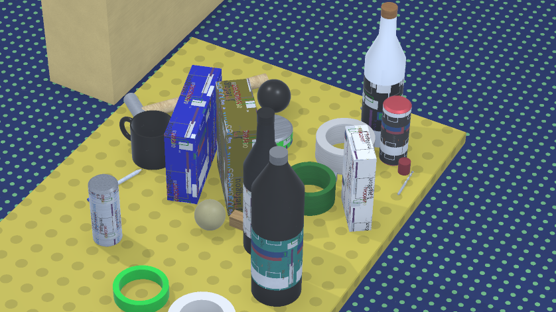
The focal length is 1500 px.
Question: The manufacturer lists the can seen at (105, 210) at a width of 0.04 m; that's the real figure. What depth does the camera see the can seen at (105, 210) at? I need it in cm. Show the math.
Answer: Actual span = 4.0 cm (given)
Endpoints: (90, 211), (119, 209)
Span in pixels = √((119 − 90)² + (211 − 209)²) = 29 px
Depth = focal length × actual span ÷ span in pixels = 1500 × 4.0 ÷ 29 = 206.9 cm
